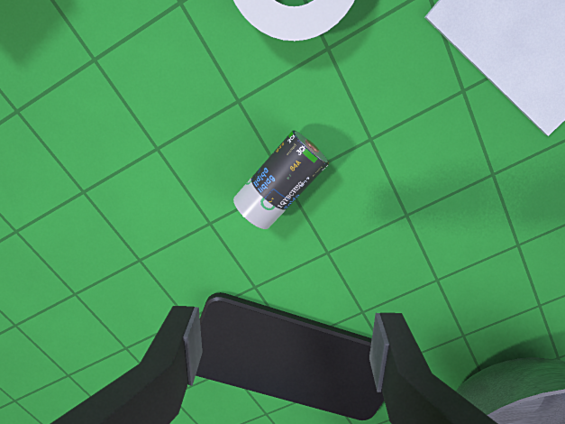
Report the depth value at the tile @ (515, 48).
7.8 inches

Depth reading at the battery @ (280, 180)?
8 inches

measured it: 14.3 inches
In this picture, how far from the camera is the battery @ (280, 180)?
14.3 inches

